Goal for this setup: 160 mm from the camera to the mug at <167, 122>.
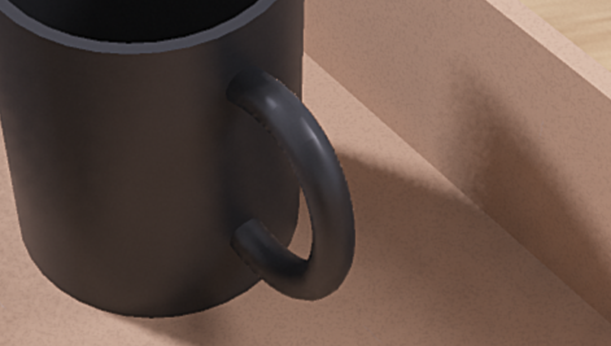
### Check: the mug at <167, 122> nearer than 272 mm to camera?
Nope

